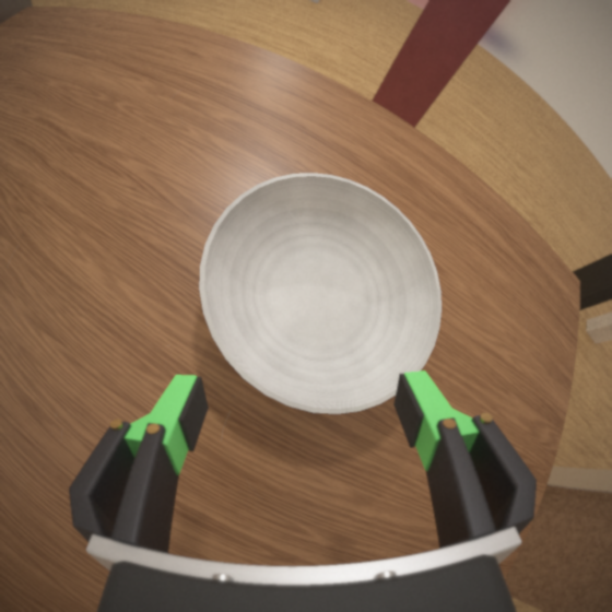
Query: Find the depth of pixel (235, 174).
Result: Approx. 250 millimeters
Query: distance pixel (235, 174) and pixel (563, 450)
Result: Approx. 1890 millimeters
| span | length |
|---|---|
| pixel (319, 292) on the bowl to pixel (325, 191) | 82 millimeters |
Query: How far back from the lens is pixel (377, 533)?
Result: Approx. 203 millimeters
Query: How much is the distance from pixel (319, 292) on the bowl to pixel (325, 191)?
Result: 82 millimeters
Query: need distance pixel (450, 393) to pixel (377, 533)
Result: Approx. 140 millimeters
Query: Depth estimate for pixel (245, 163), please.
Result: Approx. 265 millimeters
